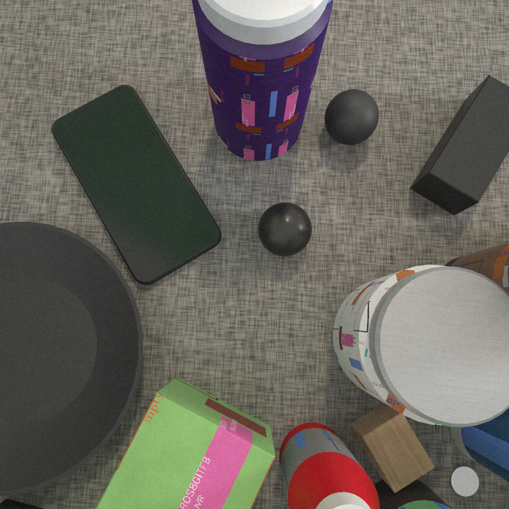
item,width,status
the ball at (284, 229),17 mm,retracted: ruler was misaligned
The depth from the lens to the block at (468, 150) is 286 mm.
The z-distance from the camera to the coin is 282 mm.
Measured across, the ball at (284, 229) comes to 37 mm.
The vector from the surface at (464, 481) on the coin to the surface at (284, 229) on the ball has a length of 214 mm.
